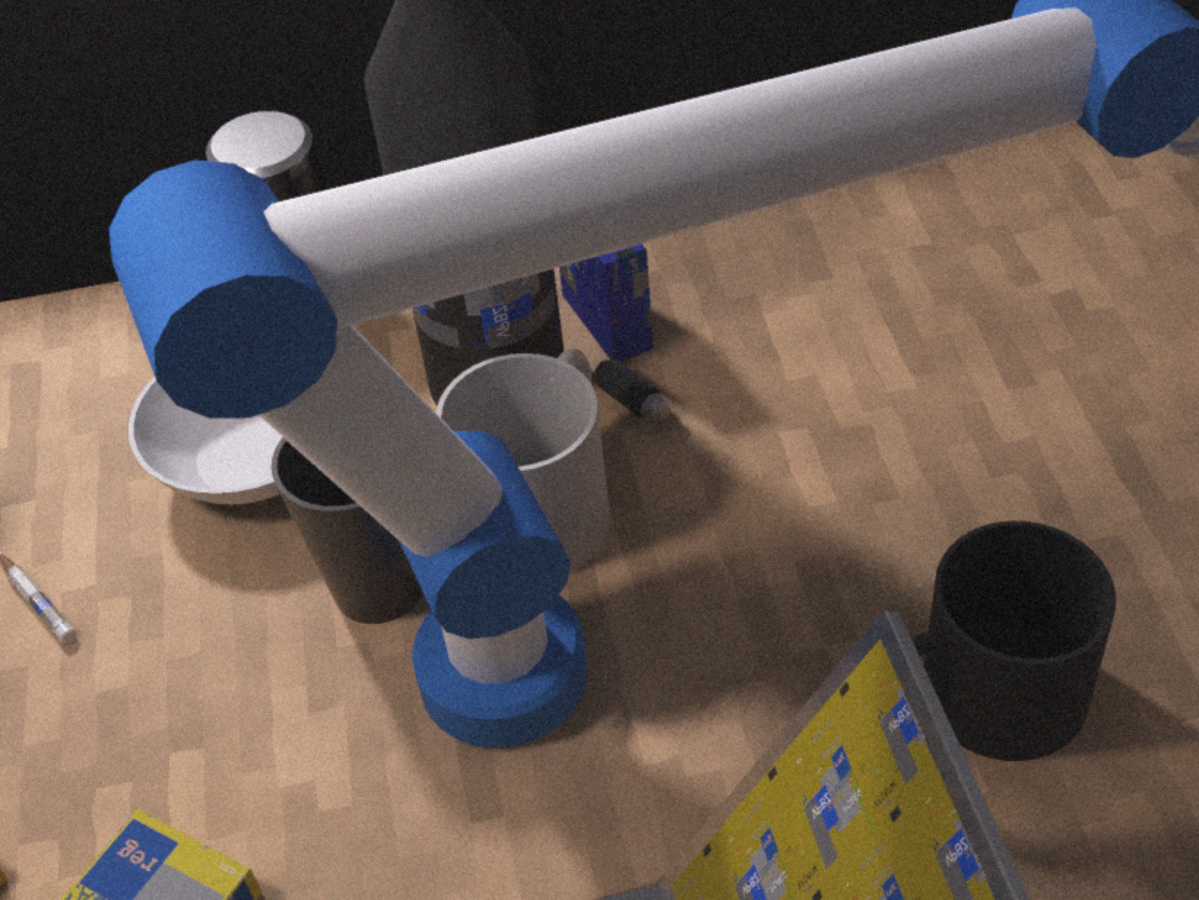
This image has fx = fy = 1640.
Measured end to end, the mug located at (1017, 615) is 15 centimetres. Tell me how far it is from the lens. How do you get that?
Real size = 15.0 cm (from the question)
Opposite edges: (978, 755), (1040, 523)
Size in pixels = sqrt((1040 - 978)^2 + (755 - 523)^2) = 240 px
Depth = focal length * real size / size in pixels = 1640 * 15.0 / 240 = 102.5 cm
